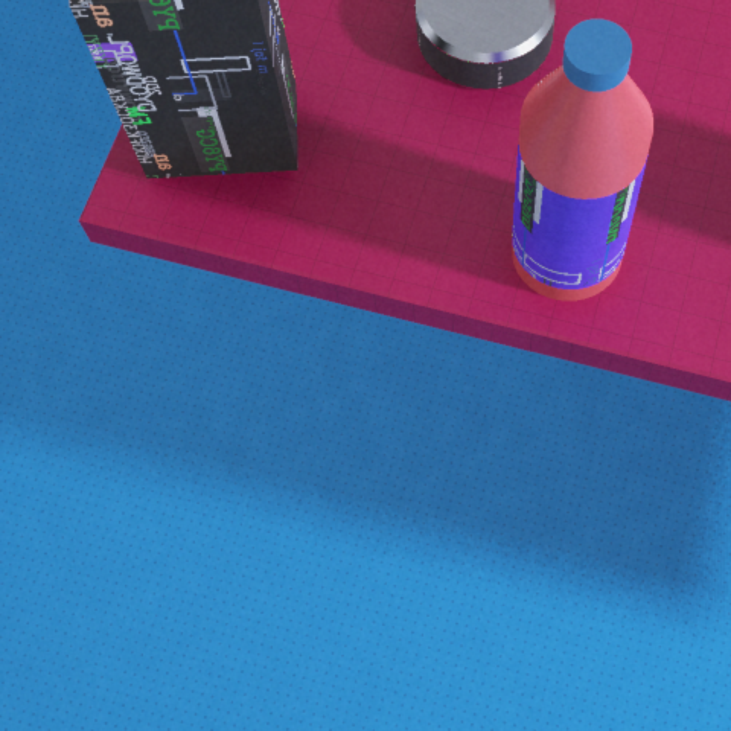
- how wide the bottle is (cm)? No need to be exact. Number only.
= 6
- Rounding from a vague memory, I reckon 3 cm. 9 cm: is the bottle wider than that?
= no
